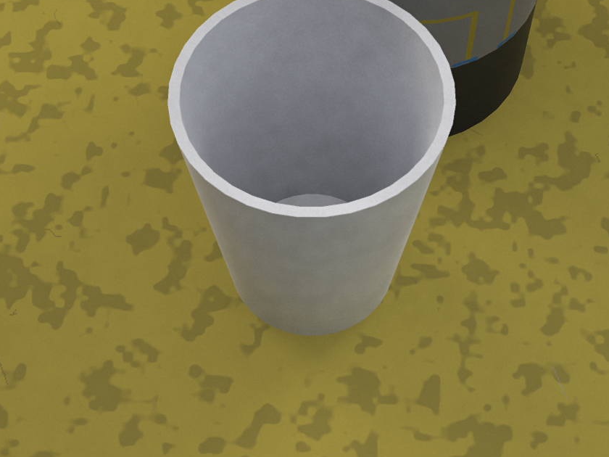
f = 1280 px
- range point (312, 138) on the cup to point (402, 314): 6.2 cm
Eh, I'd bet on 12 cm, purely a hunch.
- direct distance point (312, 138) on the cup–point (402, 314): 6.2 cm
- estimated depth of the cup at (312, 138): 39.9 cm
